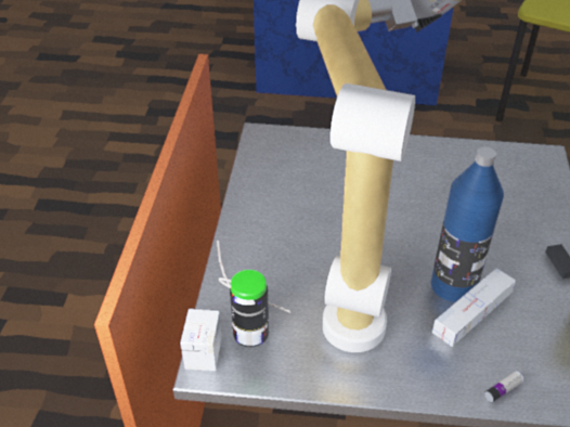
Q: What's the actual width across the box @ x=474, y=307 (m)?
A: 0.05 meters
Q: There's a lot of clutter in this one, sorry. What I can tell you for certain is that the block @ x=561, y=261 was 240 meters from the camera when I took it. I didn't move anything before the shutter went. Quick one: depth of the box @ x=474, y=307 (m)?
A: 1.28 meters
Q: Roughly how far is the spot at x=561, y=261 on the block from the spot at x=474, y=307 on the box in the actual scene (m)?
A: 0.24 meters
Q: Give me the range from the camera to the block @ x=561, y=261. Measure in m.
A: 240 meters can't be right. It looks like about 1.39 meters.
